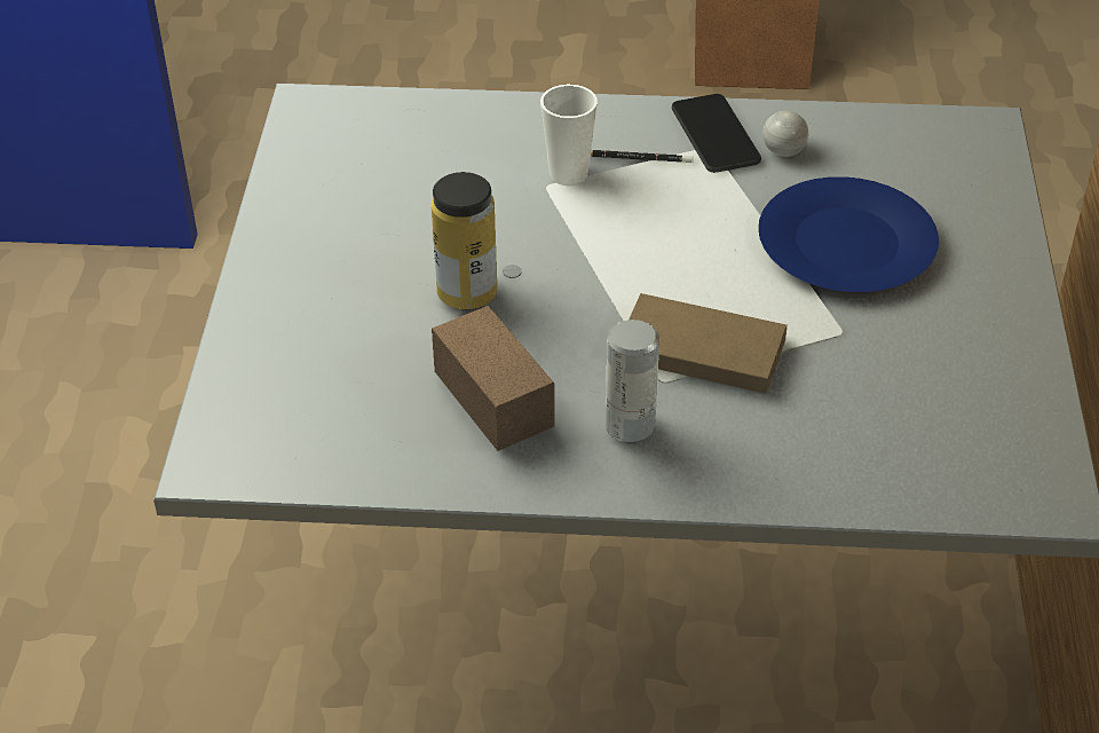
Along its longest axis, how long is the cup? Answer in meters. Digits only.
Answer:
0.12
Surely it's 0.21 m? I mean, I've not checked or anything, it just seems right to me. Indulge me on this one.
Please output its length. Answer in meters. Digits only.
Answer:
0.12
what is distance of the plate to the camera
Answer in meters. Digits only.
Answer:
2.13
